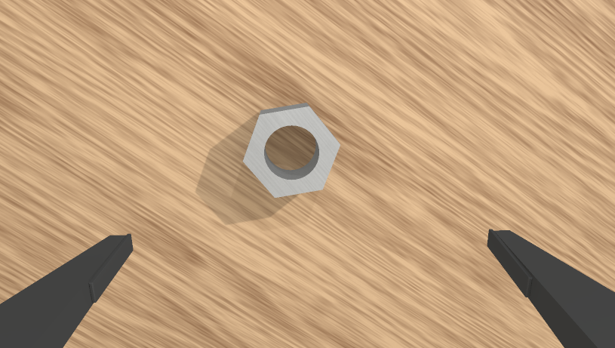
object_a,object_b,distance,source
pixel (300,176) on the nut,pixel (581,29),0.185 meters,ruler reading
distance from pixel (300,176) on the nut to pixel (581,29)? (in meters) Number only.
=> 0.185
